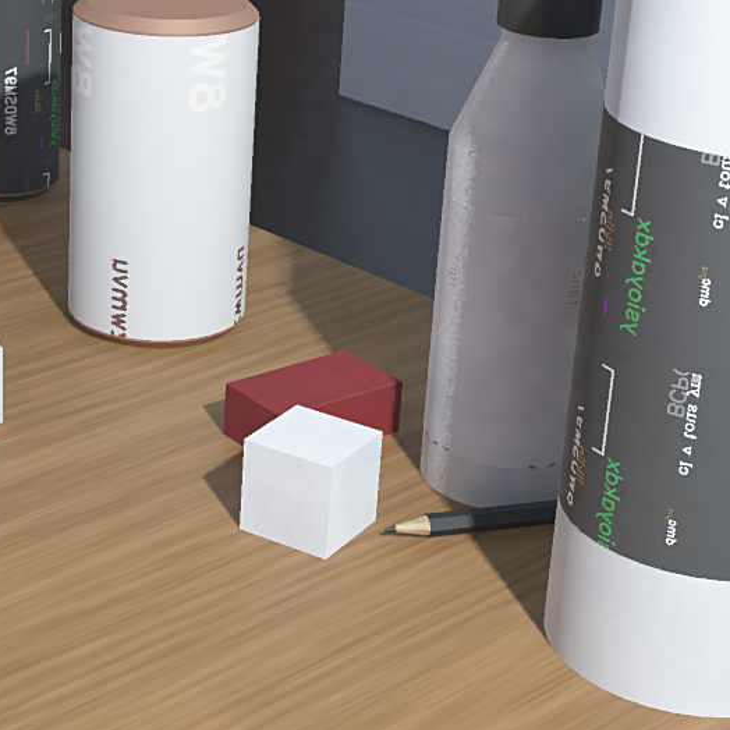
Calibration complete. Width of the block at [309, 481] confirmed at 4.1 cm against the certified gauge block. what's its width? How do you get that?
True span ≈ 4.1 cm (from the question)
There's nothing to calculate: the width is 4.1 cm.
